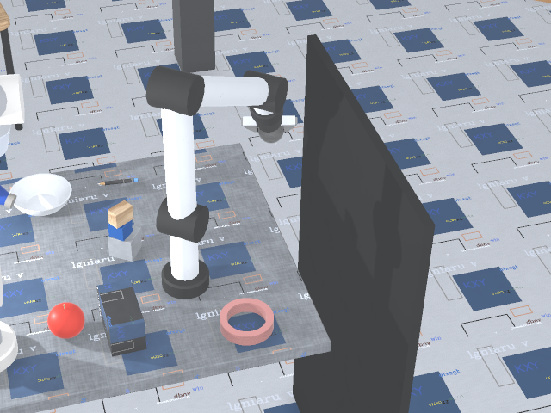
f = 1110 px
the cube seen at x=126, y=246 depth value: 2.23 meters
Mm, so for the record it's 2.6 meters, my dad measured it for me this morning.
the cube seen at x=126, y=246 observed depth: 2.6 meters
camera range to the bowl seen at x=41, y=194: 2.81 meters
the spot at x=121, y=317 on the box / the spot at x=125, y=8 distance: 3.62 meters
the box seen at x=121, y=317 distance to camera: 2.36 meters
